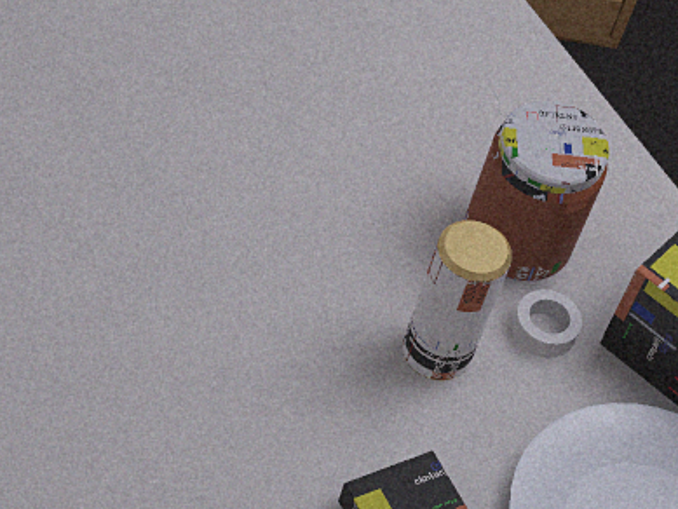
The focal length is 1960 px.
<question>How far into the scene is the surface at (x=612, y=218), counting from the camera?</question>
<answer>5.2 feet</answer>
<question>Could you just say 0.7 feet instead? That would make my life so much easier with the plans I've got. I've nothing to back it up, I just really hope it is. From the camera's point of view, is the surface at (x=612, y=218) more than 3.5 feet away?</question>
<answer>yes</answer>
